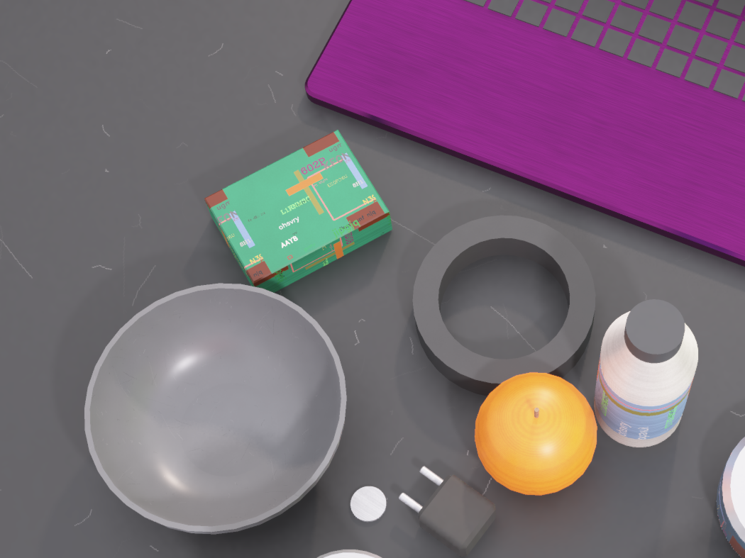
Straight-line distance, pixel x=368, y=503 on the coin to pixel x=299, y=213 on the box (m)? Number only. 0.176
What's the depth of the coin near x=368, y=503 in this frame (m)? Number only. 0.89
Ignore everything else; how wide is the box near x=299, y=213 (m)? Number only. 0.091
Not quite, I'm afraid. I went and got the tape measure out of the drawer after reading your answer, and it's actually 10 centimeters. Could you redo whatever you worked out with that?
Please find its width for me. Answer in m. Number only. 0.1
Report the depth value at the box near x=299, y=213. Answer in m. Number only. 1.026
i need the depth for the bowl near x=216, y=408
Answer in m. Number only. 1
